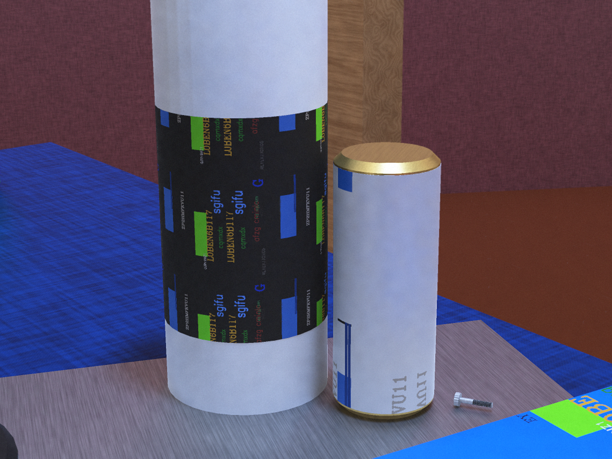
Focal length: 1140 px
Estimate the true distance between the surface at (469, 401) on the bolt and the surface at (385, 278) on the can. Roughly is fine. Close to 9 cm.
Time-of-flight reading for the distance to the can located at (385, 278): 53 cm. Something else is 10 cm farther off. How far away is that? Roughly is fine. That comes to 63 cm.
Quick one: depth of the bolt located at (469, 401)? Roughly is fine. The camera is 57 cm from the bolt located at (469, 401).
